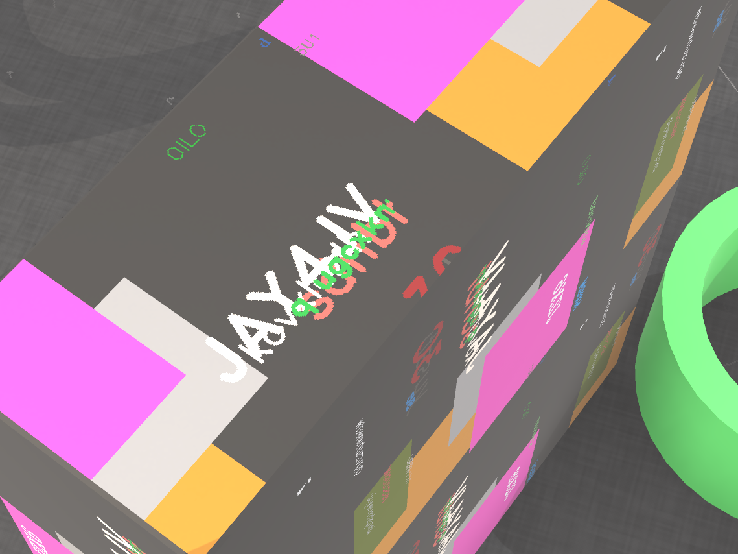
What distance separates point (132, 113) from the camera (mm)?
515 millimetres
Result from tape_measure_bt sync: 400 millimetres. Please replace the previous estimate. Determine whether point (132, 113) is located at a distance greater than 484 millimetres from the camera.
no
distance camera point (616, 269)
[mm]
287 millimetres
